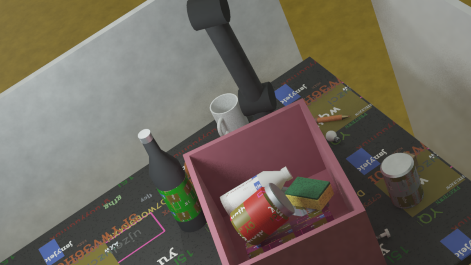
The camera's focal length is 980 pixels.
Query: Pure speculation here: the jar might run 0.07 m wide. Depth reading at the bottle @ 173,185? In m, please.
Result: approximately 2.24 m
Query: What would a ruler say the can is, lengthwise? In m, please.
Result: approximately 0.13 m
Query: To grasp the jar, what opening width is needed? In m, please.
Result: approximately 0.09 m
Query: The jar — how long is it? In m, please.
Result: approximately 0.13 m
